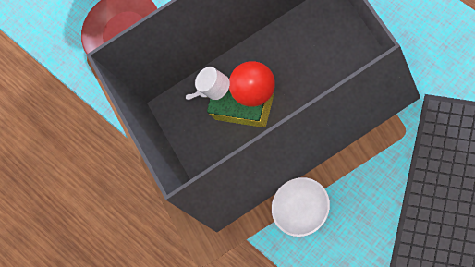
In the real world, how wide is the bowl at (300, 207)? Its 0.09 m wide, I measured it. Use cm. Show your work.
Actual span = 9.0 cm (your figure)
So the width is 9.0 cm.
